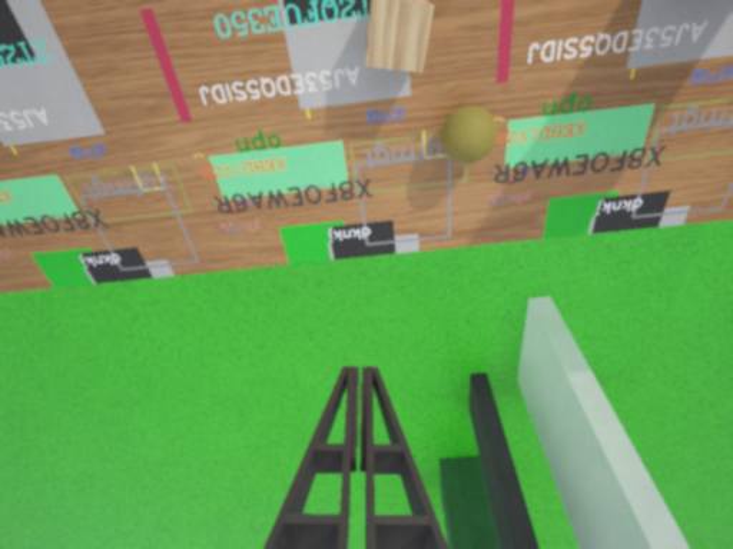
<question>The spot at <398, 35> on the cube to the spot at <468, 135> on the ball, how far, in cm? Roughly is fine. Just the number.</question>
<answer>8</answer>
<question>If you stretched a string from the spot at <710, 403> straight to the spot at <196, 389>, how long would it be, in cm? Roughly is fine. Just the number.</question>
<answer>253</answer>
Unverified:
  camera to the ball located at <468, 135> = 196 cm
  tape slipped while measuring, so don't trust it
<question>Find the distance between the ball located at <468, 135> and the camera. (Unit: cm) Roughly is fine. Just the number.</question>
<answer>31</answer>
